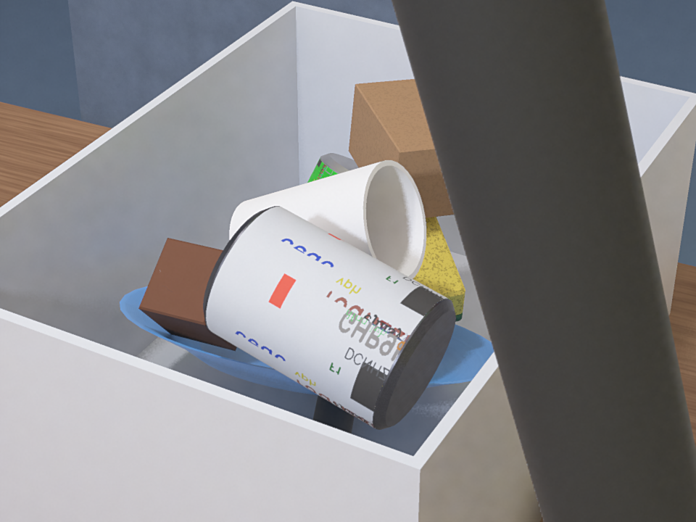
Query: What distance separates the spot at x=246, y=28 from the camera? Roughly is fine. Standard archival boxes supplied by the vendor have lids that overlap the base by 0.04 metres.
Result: approximately 2.32 metres
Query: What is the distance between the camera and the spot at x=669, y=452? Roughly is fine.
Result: approximately 0.46 metres
